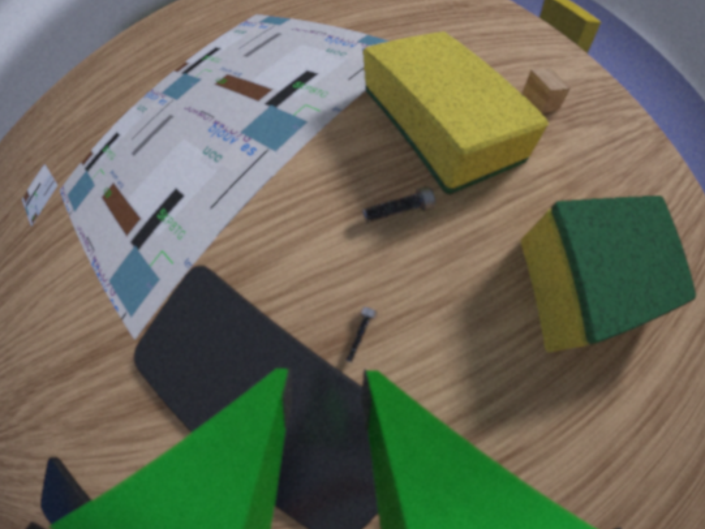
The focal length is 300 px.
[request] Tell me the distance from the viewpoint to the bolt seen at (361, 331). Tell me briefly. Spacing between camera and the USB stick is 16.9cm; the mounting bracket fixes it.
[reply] Somewhere near 13.1cm.
